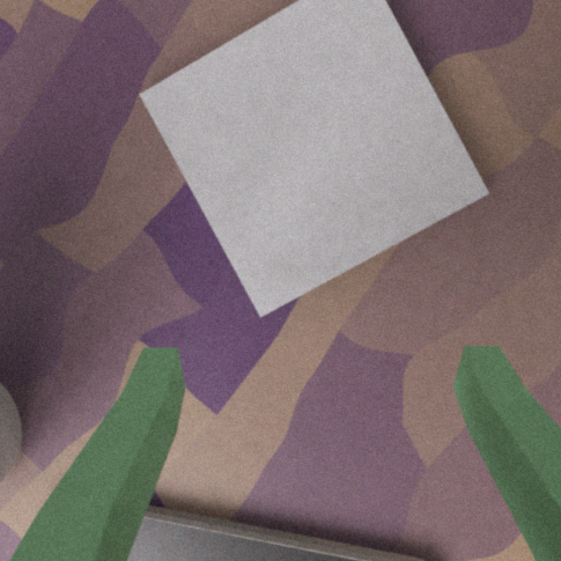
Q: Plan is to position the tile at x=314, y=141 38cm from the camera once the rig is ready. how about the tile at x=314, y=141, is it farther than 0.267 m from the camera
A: no
